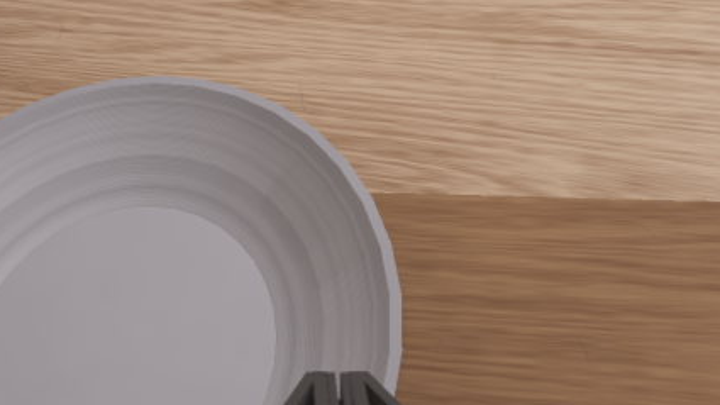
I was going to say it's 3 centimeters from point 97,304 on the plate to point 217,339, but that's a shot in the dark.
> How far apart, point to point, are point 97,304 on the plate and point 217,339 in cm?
approximately 4.2 centimeters
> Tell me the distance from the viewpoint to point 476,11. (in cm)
approximately 28.2 centimeters
